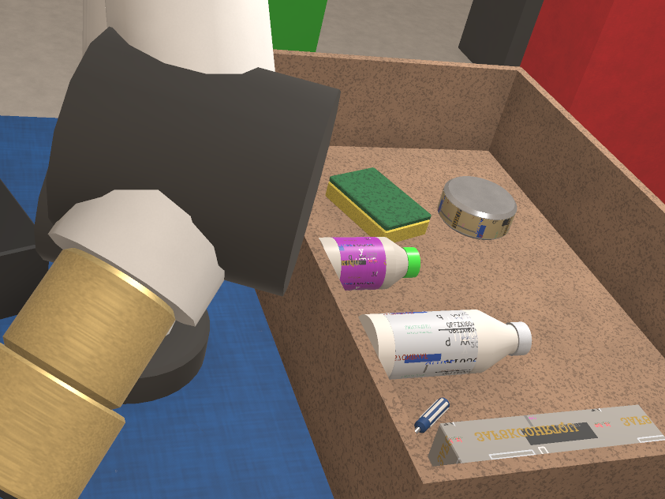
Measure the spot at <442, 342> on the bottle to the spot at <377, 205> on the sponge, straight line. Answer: 23.7 cm.
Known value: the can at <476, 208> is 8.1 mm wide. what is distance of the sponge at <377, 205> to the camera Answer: 95.1 cm.
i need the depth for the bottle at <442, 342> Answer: 74.9 cm.
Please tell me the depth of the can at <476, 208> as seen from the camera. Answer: 97.5 cm.
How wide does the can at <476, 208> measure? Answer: About 8.1 cm, going by the photo. Is 8.1 mm a typo?
